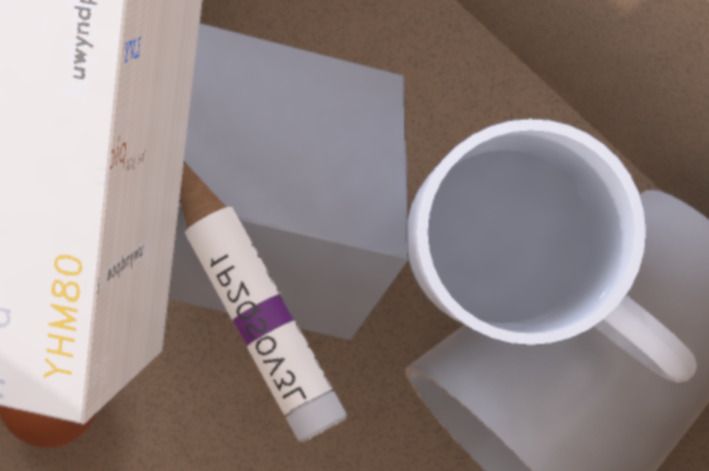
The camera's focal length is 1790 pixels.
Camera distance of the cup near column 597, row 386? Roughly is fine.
The cup near column 597, row 386 sits about 60 cm away.
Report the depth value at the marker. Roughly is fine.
Estimated at 55 cm.
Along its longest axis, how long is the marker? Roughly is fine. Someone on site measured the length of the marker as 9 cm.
9 cm, going by the figure you gave.
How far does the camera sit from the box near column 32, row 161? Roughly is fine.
It's 48 cm away.
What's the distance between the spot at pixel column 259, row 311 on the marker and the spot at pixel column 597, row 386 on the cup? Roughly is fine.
12 cm
